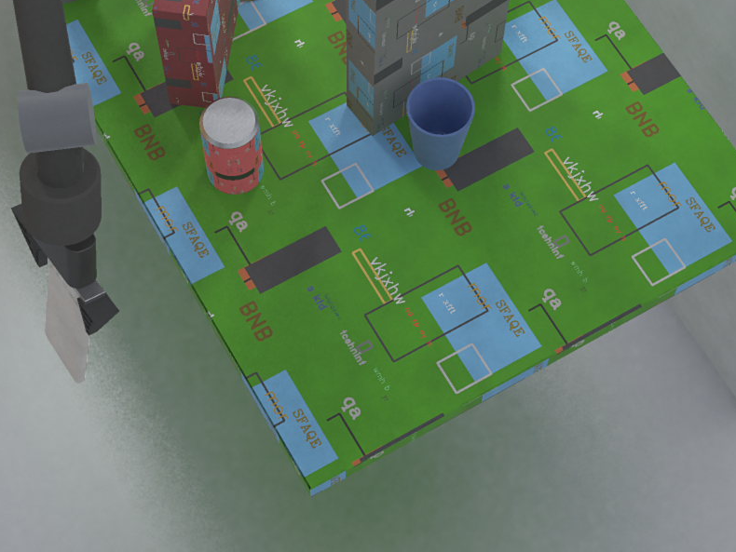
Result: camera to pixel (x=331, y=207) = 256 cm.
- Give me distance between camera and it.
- 256 cm
